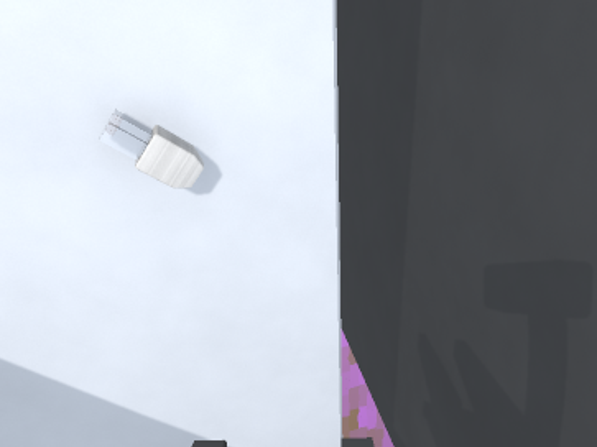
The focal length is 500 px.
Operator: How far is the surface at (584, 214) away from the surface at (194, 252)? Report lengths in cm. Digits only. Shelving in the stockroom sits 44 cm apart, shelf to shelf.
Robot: 17.2
